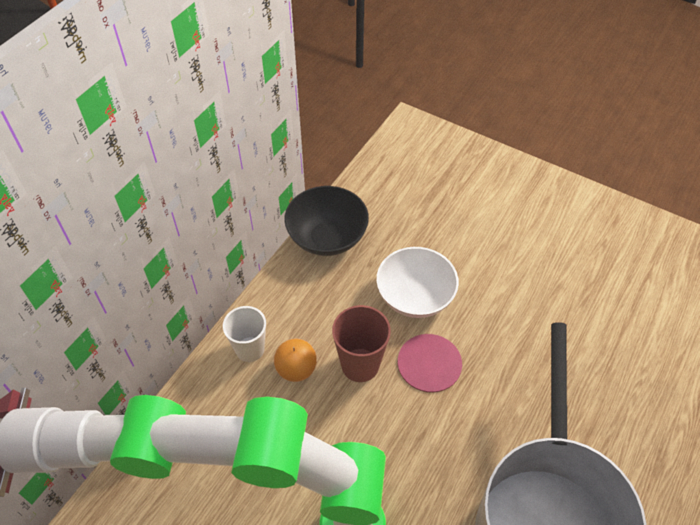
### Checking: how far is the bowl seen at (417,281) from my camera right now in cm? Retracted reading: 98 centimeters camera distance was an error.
125

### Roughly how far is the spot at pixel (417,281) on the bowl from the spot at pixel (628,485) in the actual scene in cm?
47

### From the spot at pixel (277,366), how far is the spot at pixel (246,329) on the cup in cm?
9

